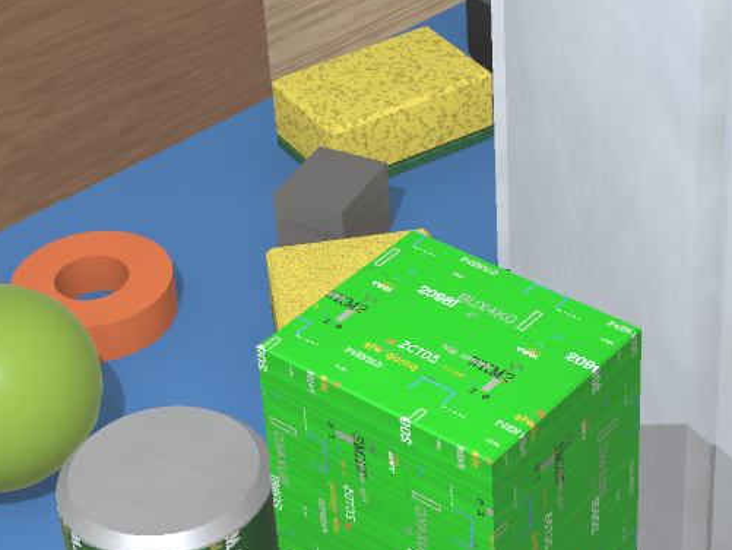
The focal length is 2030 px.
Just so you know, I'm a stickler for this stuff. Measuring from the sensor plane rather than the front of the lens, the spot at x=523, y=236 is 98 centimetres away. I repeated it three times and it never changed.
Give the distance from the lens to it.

98 centimetres.

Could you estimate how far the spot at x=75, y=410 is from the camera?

Approximately 101.1 centimetres.

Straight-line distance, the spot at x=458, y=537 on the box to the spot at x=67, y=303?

Approximately 47.7 centimetres.

